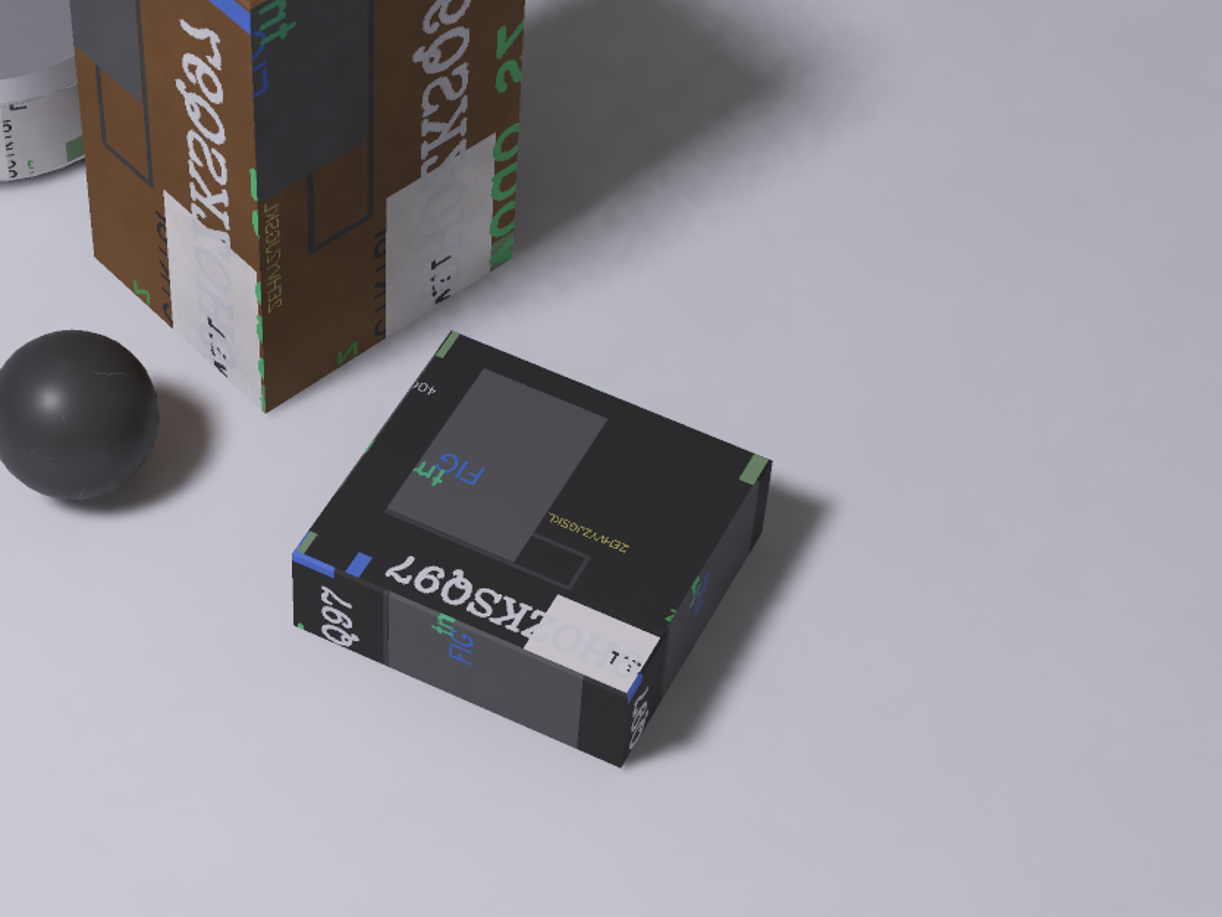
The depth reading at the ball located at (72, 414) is 29 inches.
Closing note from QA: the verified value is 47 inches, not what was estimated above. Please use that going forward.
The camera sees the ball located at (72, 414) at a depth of 47 inches.
